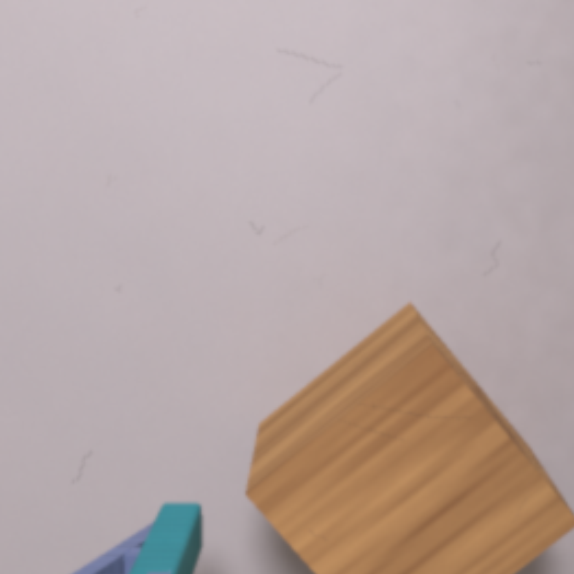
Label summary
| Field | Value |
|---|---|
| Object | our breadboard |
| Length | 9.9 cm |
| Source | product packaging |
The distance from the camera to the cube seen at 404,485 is 16.2 cm.
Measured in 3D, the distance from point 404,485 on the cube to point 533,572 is 6.1 cm.
